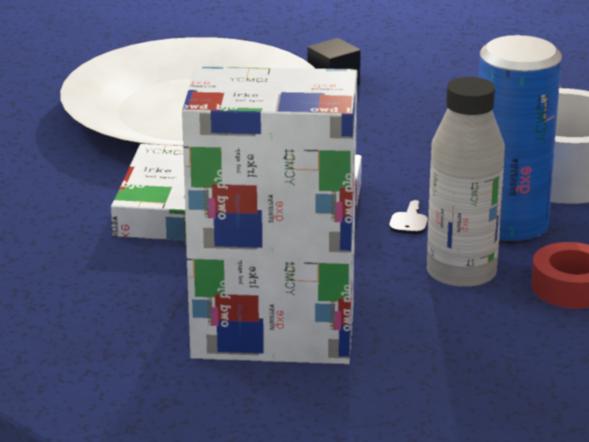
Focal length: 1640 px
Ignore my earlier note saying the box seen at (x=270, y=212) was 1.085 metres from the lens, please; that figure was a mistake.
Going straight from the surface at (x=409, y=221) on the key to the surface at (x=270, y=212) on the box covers 0.219 metres.
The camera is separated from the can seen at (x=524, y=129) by 1.078 metres.
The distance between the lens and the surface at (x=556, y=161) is 1.161 metres.
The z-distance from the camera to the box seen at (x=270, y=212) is 0.947 metres.
